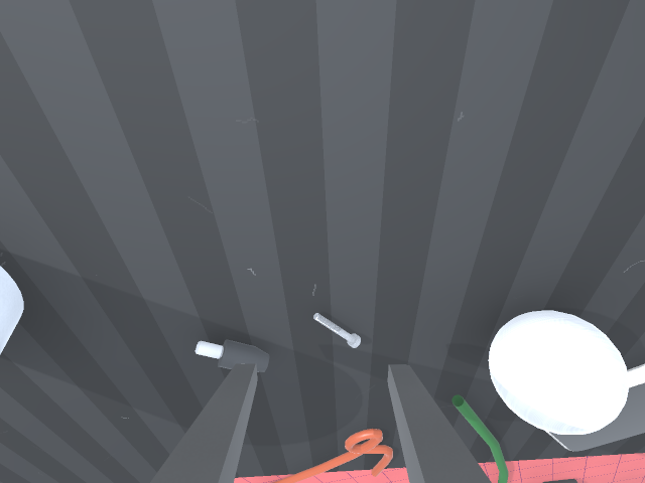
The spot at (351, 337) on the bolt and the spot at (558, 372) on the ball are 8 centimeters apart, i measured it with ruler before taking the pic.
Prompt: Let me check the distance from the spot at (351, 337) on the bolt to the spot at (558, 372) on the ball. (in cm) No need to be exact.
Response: 8 centimeters

